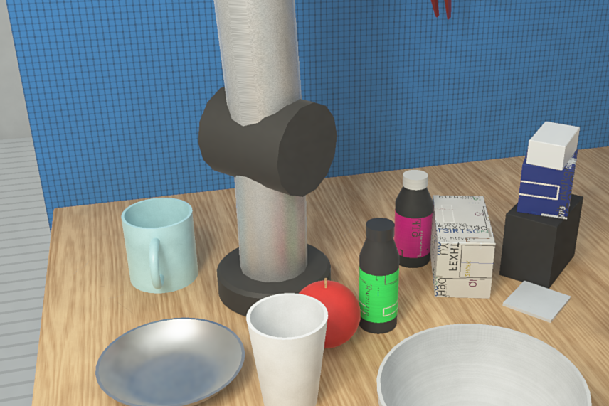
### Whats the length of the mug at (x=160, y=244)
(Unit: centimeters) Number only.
11.6

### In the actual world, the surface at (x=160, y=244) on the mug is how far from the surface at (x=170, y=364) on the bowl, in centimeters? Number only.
15.5

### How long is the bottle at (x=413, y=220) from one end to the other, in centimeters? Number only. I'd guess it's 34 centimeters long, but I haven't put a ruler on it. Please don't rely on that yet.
12.3

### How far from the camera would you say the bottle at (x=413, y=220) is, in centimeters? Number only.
93.9

